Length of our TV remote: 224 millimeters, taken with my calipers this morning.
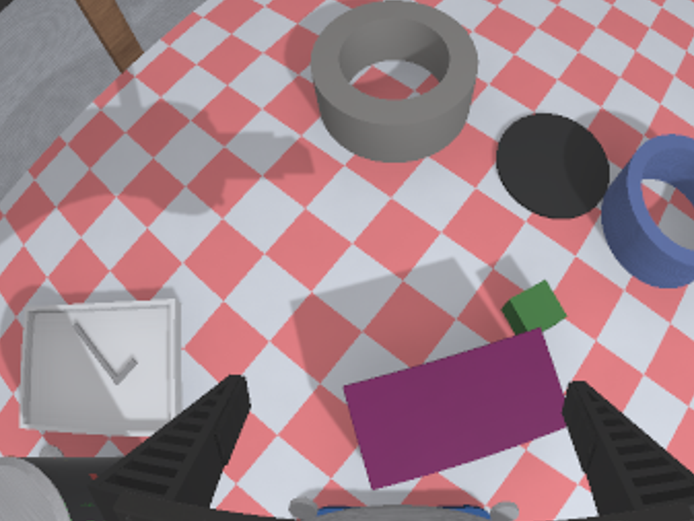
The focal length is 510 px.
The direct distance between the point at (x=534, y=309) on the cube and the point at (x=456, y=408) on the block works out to 85 millimeters.
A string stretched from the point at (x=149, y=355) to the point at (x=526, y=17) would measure 402 millimeters.
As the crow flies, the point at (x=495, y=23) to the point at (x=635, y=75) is 130 millimeters.
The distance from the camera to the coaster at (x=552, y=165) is 337 millimeters.
